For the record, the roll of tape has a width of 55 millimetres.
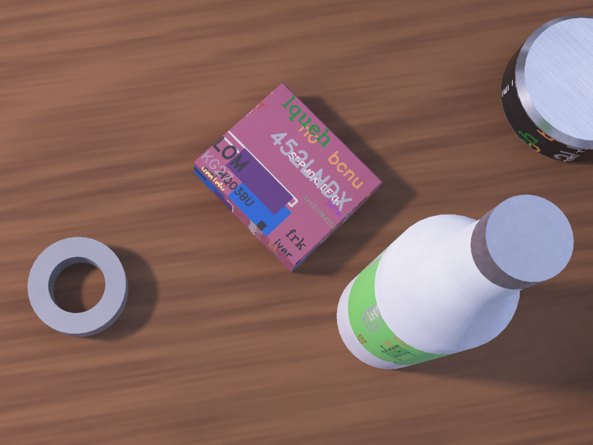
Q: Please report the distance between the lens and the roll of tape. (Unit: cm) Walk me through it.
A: Physical size = 5.5 cm (your figure)
Edges: (33, 309), (121, 265)
Size in the image = √((121 − 33)² + (309 − 265)²) = 98 px
Focal length ≈ 890 px
Distance = focal length × physical size / size in the image = 890 × 5.5 / 98 = 49.9 cm
